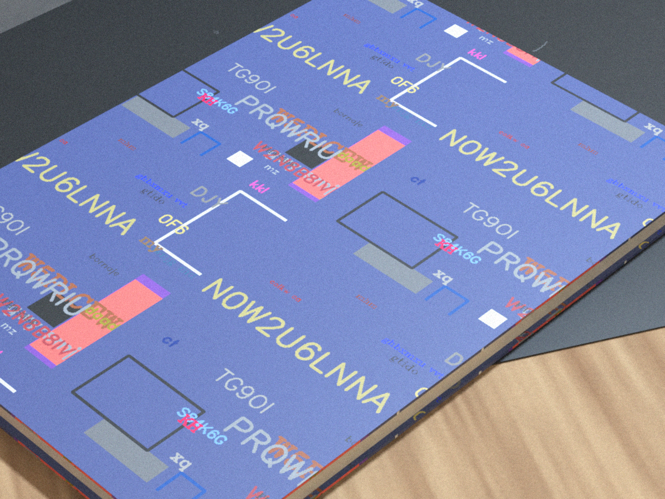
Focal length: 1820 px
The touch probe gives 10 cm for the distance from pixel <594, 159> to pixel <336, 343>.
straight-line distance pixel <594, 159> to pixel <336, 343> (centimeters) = 10
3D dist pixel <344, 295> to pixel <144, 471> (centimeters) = 7
